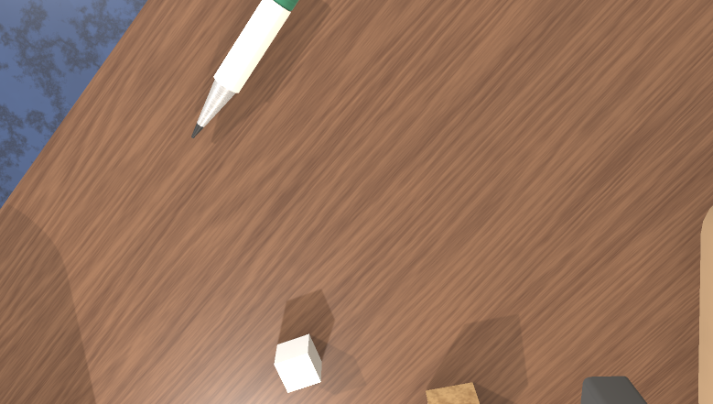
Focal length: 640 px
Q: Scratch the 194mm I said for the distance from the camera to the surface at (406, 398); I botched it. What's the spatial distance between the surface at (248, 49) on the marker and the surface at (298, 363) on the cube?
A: 197mm
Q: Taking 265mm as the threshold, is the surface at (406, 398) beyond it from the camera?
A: yes
